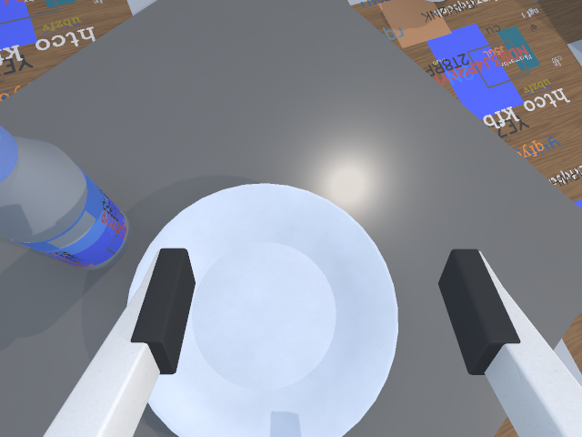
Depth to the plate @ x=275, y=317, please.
294 mm
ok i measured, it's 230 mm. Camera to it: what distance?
230 mm
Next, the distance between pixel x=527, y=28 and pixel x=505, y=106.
78 mm
